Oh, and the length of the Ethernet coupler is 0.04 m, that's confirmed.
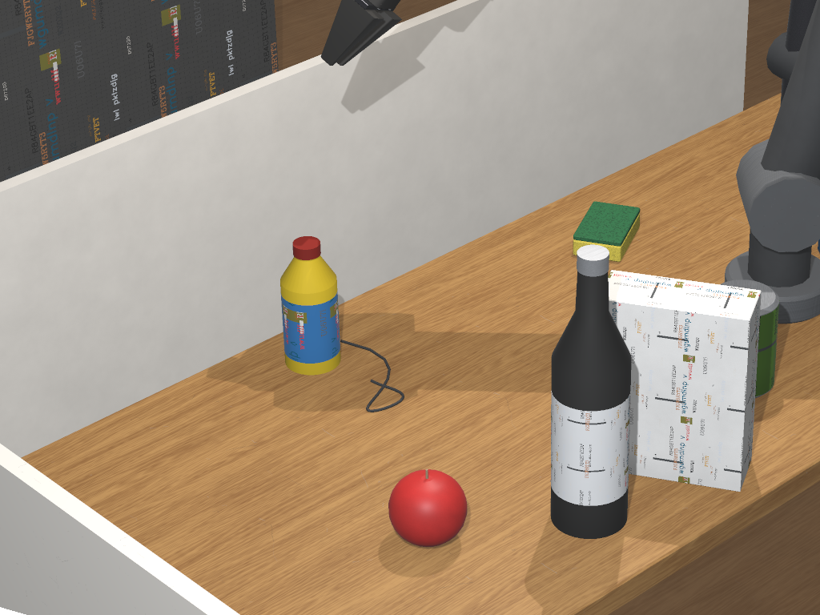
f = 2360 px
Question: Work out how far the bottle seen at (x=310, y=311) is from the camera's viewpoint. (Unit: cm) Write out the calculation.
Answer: Real span ≈ 15.6 cm
Opposite edges: (306, 236), (313, 374)
Span in pixels = √((313 − 306)² + (374 − 236)²) = 138 px
Depth = focal length × real span ÷ span in pixels = 2360 × 15.6 ÷ 138 = 266.8 cm
